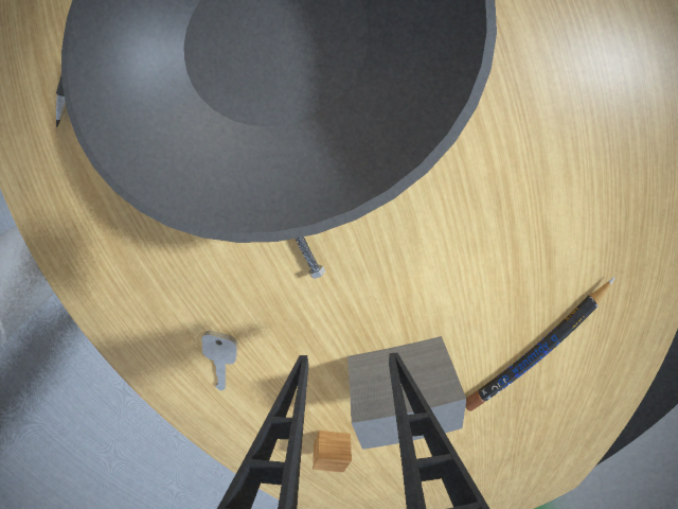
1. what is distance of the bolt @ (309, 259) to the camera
Approx. 126 mm.
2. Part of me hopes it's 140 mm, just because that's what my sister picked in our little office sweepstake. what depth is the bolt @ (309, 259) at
Approx. 126 mm.
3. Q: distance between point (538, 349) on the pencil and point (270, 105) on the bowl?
Approx. 197 mm.
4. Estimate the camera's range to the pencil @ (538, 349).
Approx. 155 mm.
